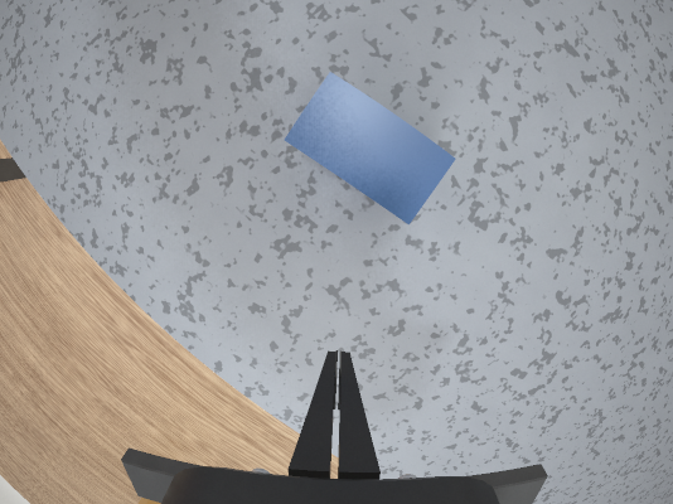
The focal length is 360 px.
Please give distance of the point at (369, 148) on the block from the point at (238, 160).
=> around 94mm
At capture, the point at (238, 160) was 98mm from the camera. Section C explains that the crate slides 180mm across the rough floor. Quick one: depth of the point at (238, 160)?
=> 98mm
